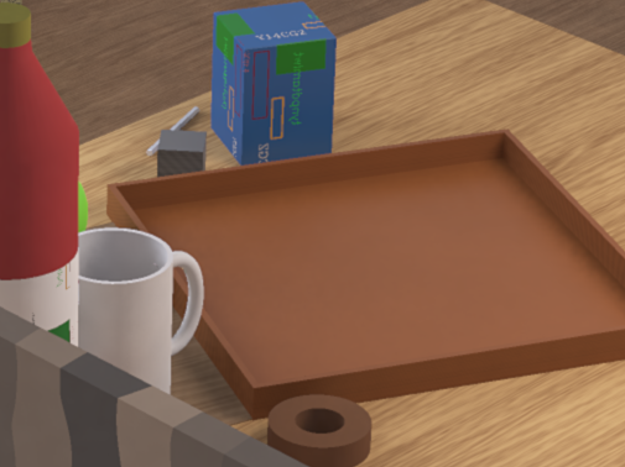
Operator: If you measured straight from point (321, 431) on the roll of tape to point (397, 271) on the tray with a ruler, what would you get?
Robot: 0.23 m
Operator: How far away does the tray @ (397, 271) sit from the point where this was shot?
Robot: 2.52 m
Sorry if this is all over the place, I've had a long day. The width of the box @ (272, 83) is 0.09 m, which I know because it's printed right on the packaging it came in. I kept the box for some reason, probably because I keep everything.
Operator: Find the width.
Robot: 0.09 m
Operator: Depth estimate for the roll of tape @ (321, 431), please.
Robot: 2.27 m
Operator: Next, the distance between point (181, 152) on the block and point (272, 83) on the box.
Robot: 0.09 m
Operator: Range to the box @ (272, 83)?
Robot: 2.58 m
